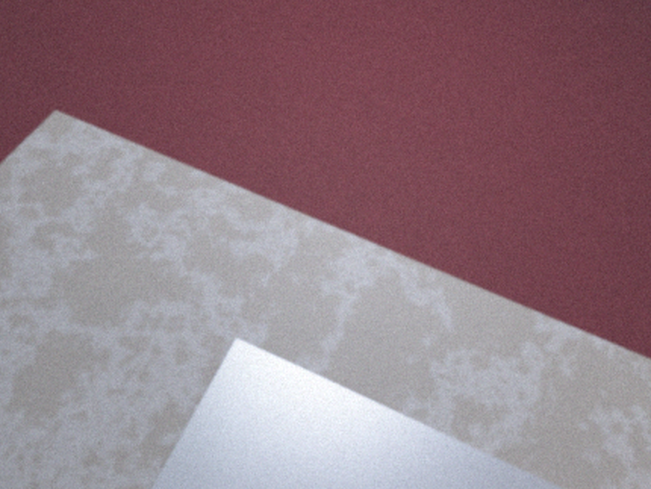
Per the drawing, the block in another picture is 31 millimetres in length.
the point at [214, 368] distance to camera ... 333 millimetres
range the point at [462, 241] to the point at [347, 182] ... 357 millimetres
